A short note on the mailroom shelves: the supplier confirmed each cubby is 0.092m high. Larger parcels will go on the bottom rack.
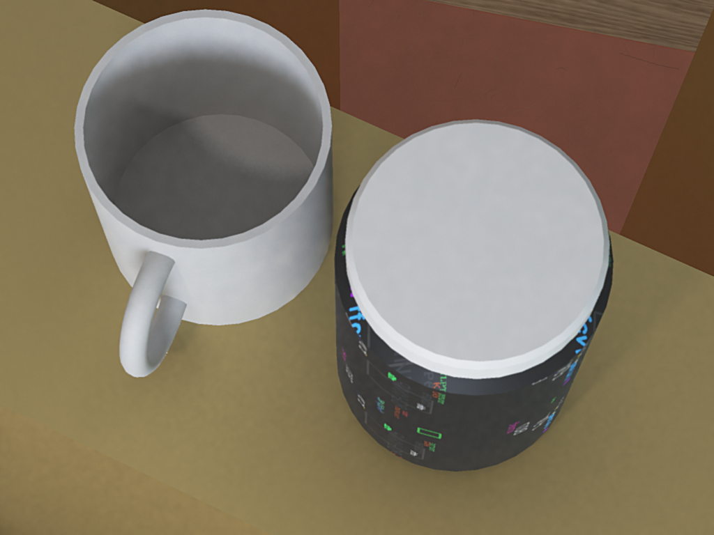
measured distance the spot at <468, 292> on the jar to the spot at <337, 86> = 0.778m.
